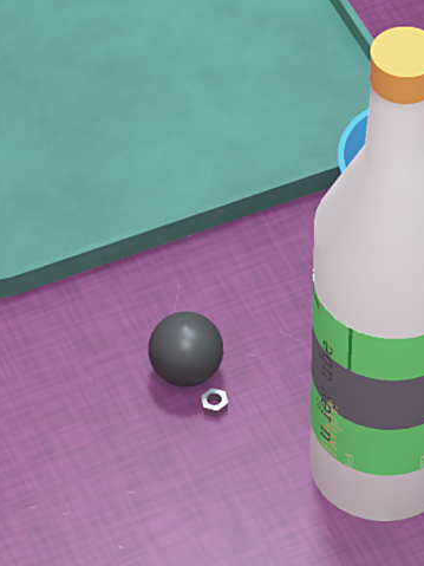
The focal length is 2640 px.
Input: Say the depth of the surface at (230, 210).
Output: It's 4.8 feet away.
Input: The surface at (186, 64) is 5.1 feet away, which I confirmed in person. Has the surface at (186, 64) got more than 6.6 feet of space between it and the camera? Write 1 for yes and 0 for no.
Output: 0
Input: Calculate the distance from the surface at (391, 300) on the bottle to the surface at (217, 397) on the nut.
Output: Straight line: 0.7 feet.
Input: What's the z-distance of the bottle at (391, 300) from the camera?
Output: 4 feet.
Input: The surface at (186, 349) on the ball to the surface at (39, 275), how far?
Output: Straight line: 0.4 feet.
